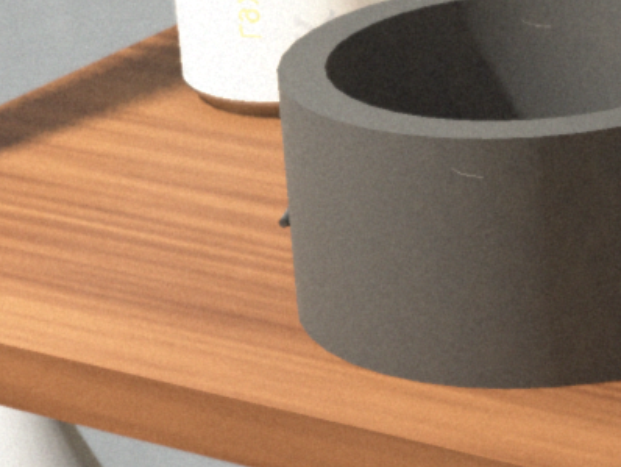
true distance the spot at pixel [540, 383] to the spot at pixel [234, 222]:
11.2 centimetres
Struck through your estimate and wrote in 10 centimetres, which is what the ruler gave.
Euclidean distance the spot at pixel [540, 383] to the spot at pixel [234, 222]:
10 centimetres
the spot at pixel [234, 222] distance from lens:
66.8 centimetres
